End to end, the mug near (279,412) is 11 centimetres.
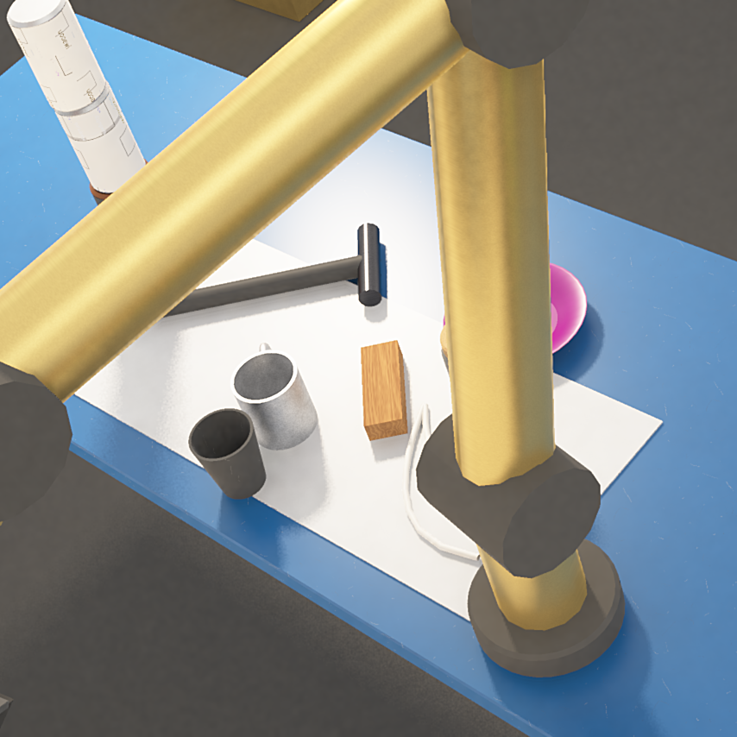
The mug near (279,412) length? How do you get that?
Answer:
Real size: about 11.0 cm, as given
No estimate is needed, so the answer is 11.0 cm.
